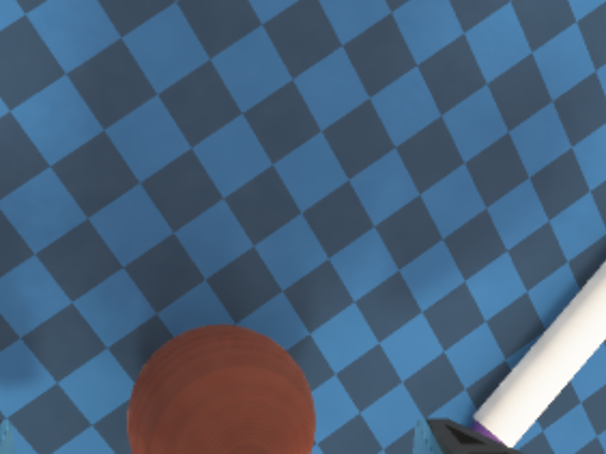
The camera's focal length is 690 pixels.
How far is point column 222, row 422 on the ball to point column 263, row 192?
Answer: My estimate is 54 millimetres.
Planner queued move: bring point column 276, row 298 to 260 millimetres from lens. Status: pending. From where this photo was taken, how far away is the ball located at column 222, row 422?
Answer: 125 millimetres or so.
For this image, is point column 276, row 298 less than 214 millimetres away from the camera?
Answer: Yes.
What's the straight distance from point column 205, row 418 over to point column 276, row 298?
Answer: Just about 45 millimetres.
